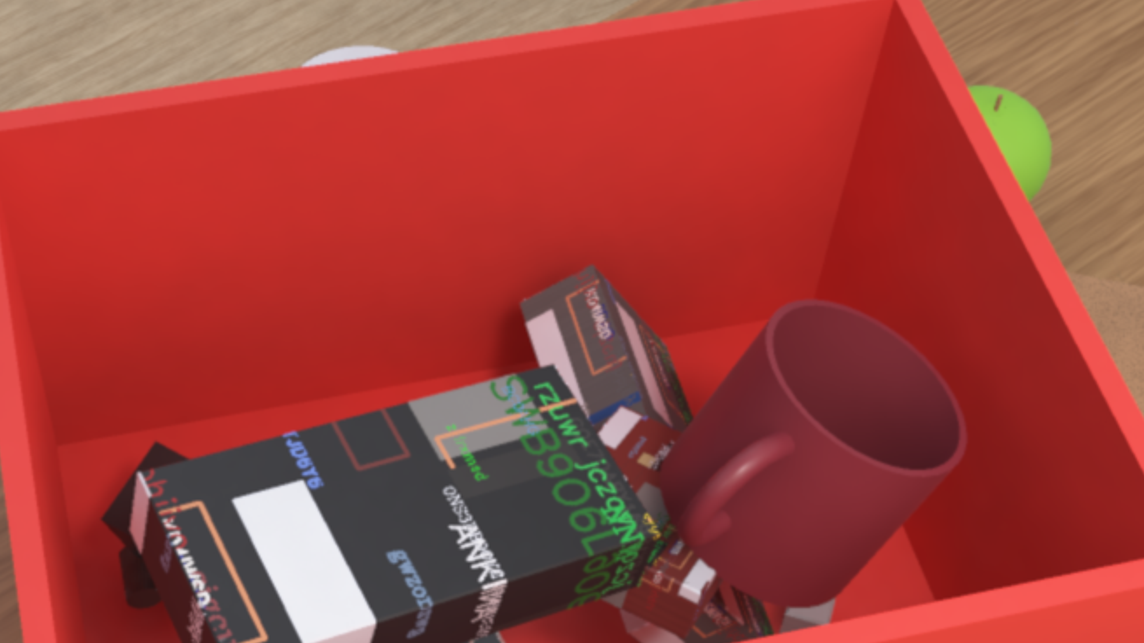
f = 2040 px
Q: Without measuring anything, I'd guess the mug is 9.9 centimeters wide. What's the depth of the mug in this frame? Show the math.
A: Physical size ≈ 11.9 cm
Opposite edges: (714, 570), (904, 341)
Apparent size = √((904 − 714)² + (570 − 341)²) = 298 px
Distance = focal length × physical size ÷ apparent size = 2040 × 11.9 ÷ 298 = 81.5 cm
